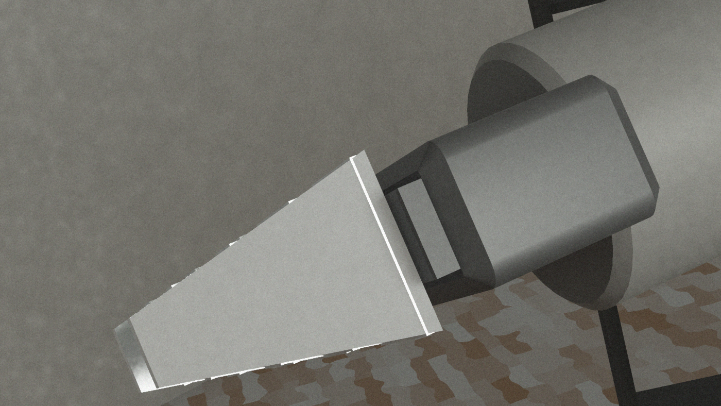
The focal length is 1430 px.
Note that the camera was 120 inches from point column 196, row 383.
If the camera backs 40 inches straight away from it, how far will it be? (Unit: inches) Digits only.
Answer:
160
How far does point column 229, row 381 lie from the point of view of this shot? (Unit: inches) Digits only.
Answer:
119
